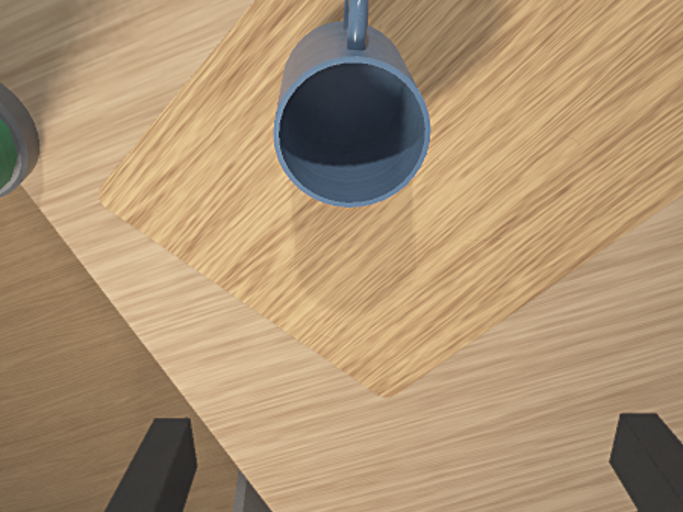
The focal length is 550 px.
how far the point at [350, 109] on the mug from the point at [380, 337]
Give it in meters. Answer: approx. 0.213 meters
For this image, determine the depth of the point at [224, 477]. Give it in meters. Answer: approx. 2.1 meters
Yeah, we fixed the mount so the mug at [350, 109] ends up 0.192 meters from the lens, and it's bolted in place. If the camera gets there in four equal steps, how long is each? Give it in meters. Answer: 0.048 meters
